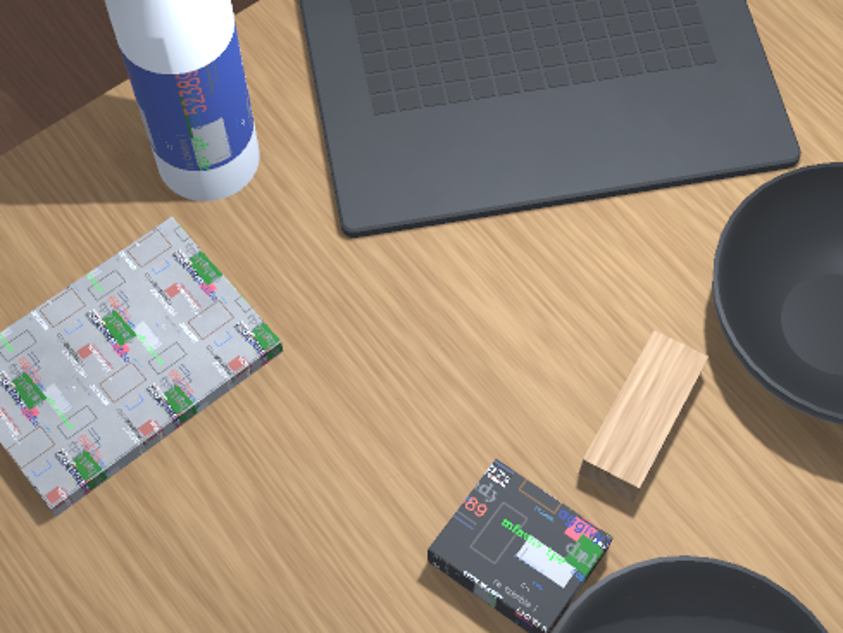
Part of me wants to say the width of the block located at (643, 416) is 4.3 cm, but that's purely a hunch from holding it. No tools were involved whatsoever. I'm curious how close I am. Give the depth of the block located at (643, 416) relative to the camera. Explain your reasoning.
Physical size ≈ 3.9 cm
Edge pixels: (616, 400), (669, 428)
Size in the image = √((669 - 616)² + (428 - 400)²) = 60 px
Focal length ≈ 1320 px
Depth = focal length · physical size / size in the image = 1320 · 3.9 / 60 = 85.8 cm
